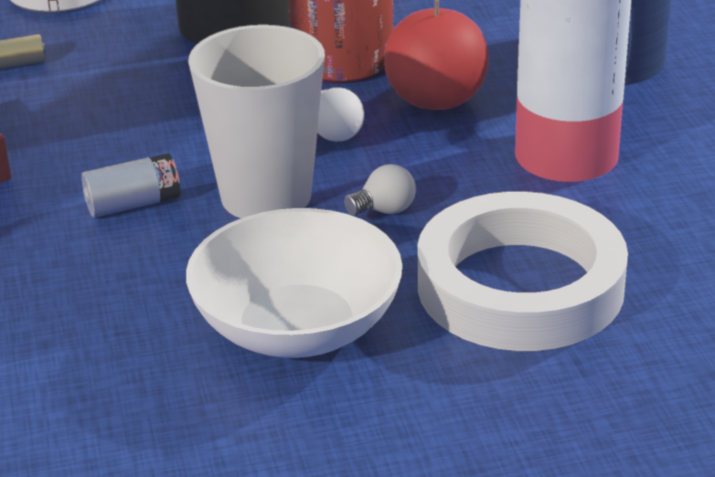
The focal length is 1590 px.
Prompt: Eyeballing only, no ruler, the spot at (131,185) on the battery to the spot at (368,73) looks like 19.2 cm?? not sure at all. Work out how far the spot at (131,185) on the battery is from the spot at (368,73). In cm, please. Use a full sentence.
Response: A string stretched from the spot at (131,185) on the battery to the spot at (368,73) would measure 19.6 cm.

